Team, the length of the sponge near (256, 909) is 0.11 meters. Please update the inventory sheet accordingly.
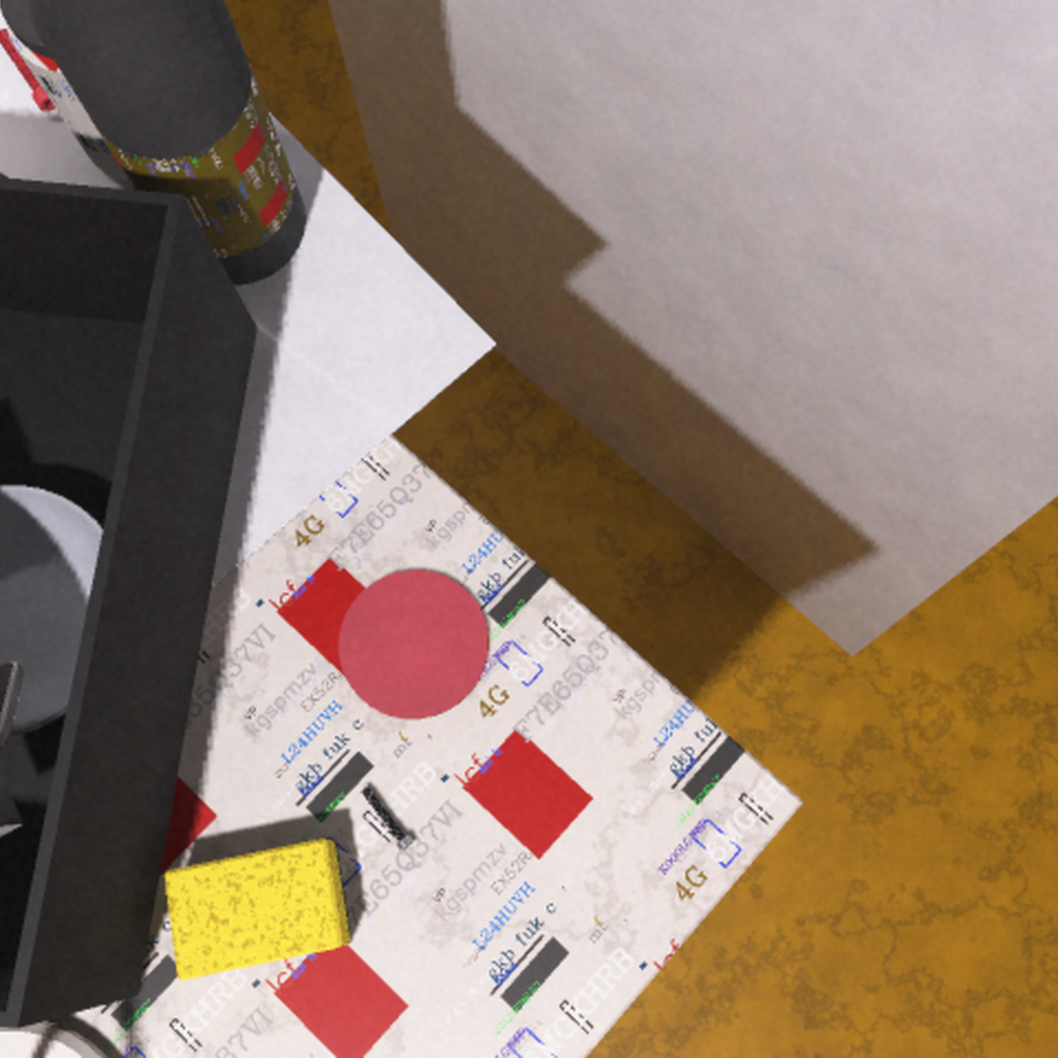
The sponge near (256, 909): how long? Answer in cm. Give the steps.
True span = 11.0 cm (from the question)
So the length is 11.0 cm.
